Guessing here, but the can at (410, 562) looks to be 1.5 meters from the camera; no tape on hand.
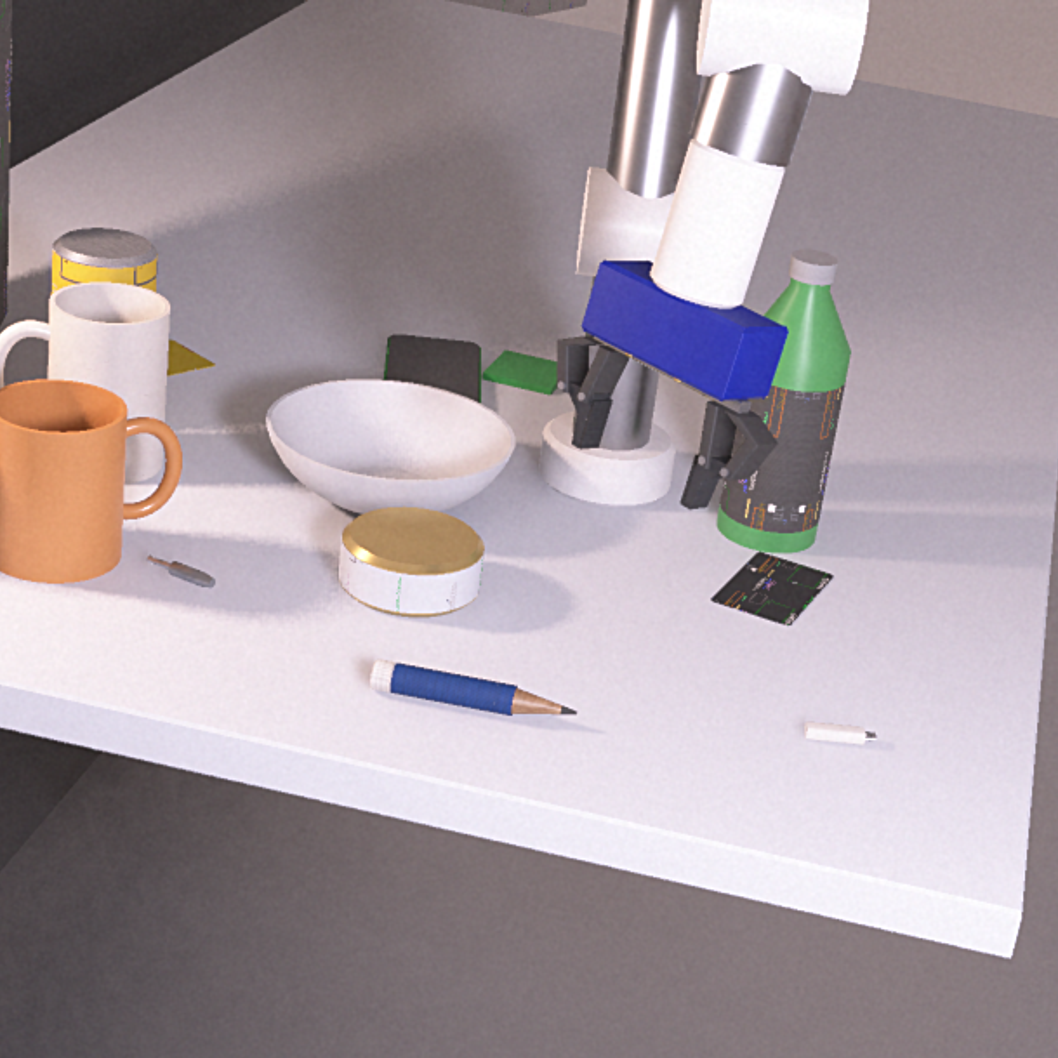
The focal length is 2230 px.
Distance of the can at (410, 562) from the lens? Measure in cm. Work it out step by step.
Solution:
Actual span: about 8.2 cm
Opposite edges: (341, 555), (481, 568)
Span in pixels = sqrt((481 - 341)^2 + (568 - 555)^2) = 141 px
Depth = focal length * actual span / span in pixels = 2230 * 8.2 / 141 = 129.7 cm
